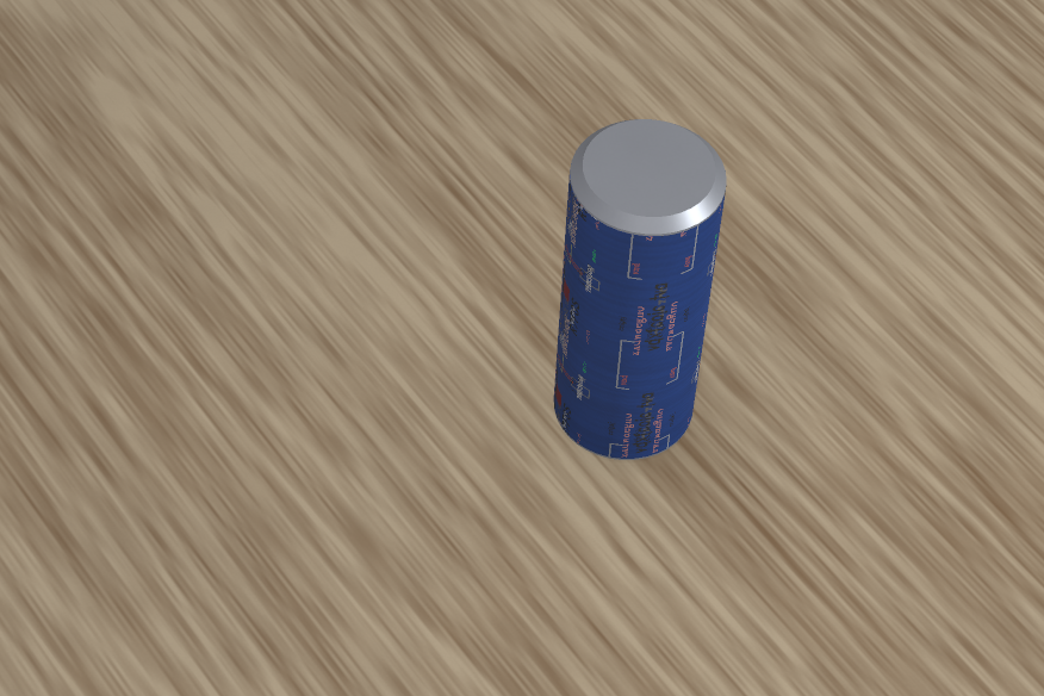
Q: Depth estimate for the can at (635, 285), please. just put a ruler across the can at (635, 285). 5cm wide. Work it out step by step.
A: Real span = 5.0 cm (from the question)
Endpoints: (563, 280), (708, 298)
Apparent span = √((708 − 563)² + (298 − 280)²) = 146 px
Focal length ≈ 2350 px
Distance from the camera = focal length × real span / apparent span = 2350 × 5.0 / 146 = 80.5 cm
